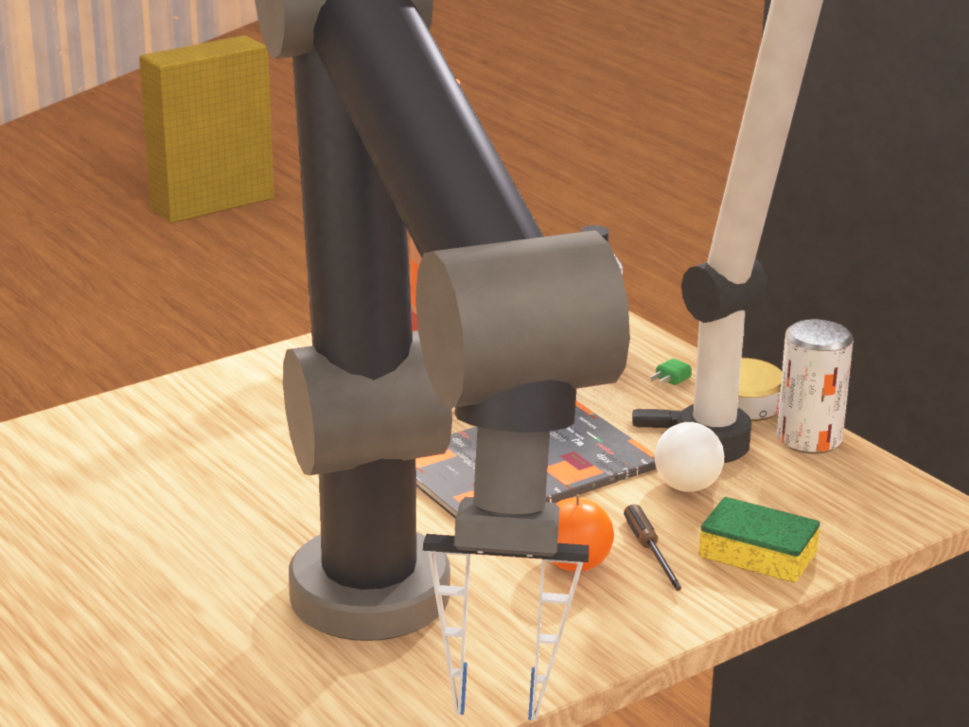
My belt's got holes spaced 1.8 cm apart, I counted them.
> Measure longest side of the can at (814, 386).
I make the can at (814, 386) about 13 cm.
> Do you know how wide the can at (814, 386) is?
6 cm or so.
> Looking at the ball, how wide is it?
roughly 7 cm
